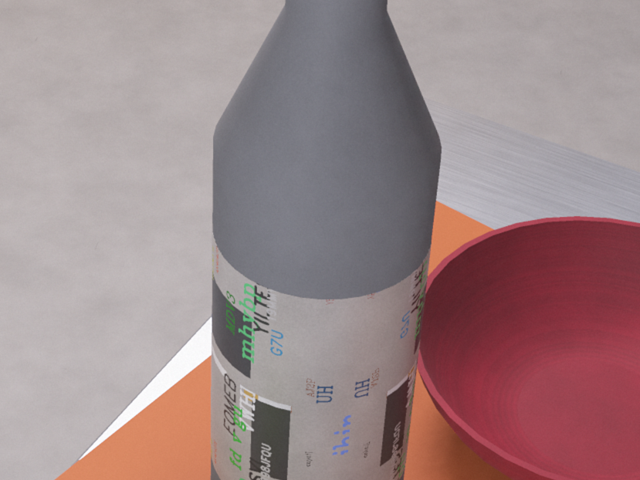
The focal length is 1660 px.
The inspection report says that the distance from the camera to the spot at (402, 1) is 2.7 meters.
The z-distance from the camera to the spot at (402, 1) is 2.7 meters.
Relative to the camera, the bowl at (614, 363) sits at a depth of 0.925 meters.
